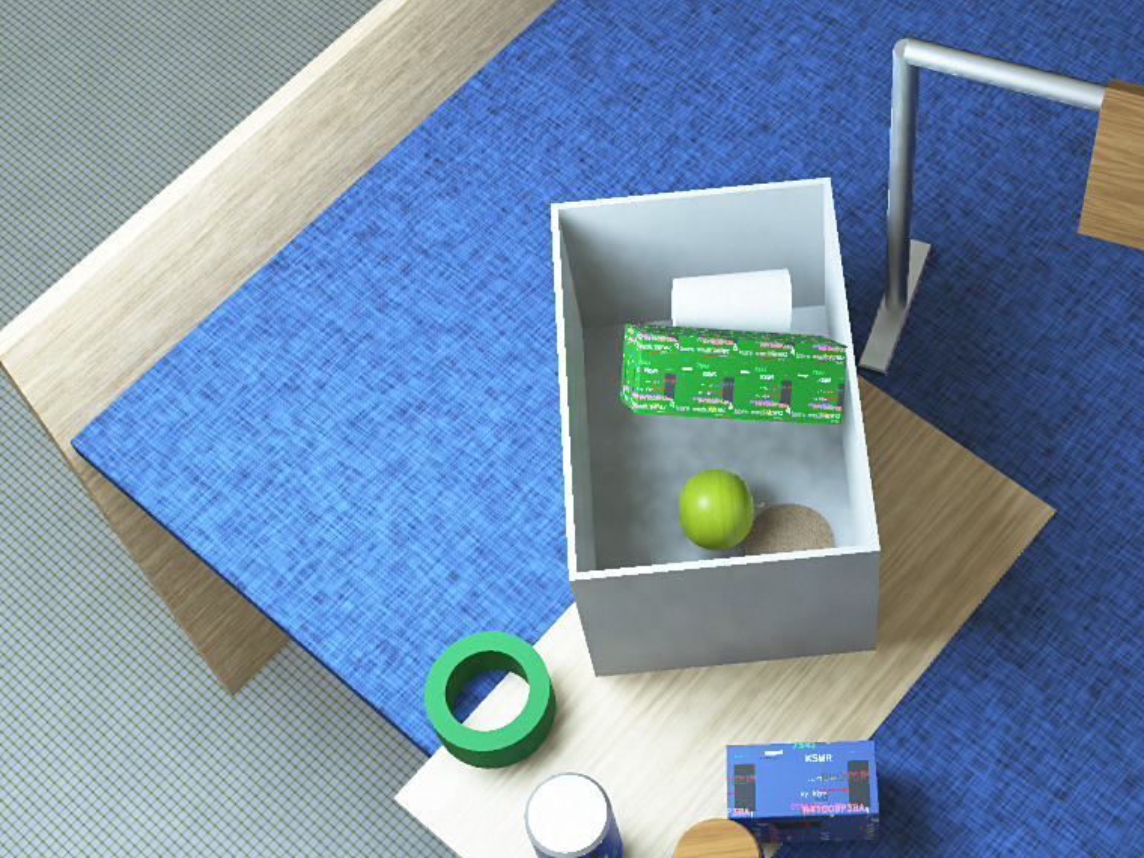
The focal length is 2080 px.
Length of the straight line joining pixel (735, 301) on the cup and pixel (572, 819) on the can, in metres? 0.48 m
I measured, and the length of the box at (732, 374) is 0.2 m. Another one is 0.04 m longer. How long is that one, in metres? 0.24 m
